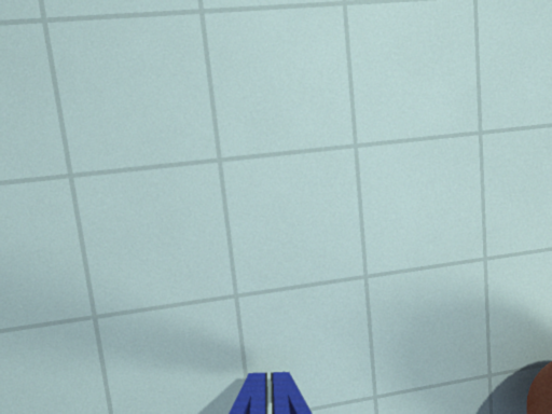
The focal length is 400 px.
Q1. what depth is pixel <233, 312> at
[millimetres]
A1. 112 millimetres

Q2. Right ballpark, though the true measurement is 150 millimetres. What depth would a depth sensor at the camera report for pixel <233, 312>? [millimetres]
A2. 150 millimetres

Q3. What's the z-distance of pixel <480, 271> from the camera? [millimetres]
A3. 163 millimetres

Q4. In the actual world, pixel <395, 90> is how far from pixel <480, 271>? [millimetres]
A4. 81 millimetres

